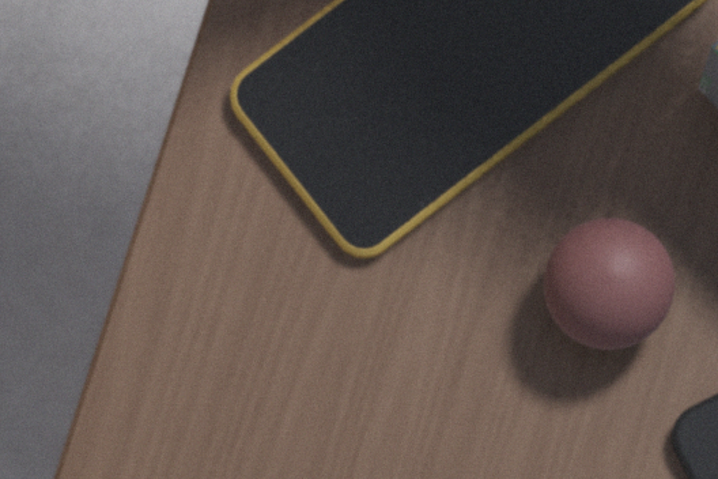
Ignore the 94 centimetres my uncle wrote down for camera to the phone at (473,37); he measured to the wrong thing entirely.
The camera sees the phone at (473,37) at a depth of 152 centimetres.
